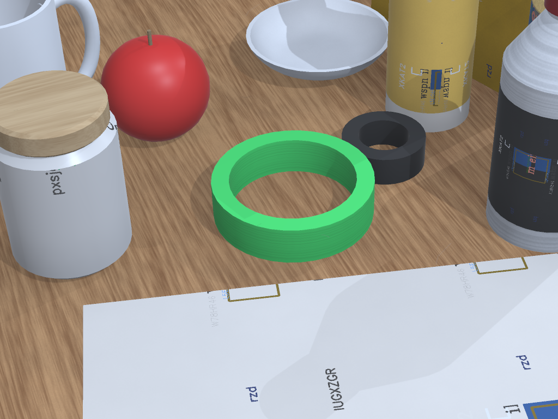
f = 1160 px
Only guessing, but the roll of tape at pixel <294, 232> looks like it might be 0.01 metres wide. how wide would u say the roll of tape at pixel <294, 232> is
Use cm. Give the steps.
Depth ≈ 67.4 cm
Edges: (212, 196), (374, 196)
Size in pixels = 374 - 212 = 162 px
Physical size = depth × size in pixels / focal length = 67.4 × 162 / 1160 = 9.4 cm
